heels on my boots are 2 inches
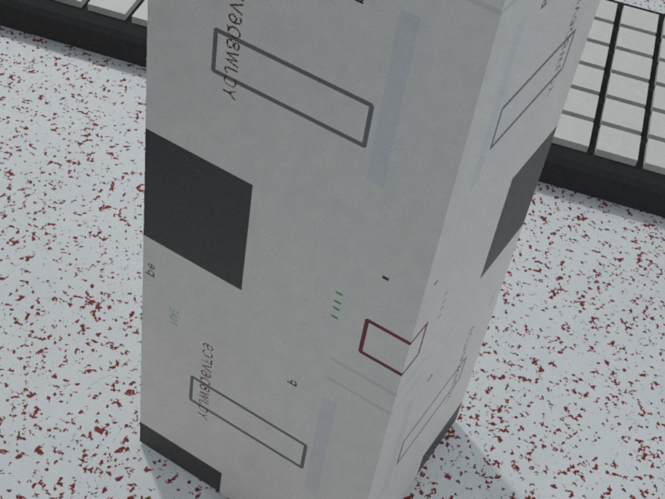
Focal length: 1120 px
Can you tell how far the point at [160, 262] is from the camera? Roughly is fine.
11 inches
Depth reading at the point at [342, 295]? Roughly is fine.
9 inches
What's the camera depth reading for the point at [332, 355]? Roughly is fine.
10 inches
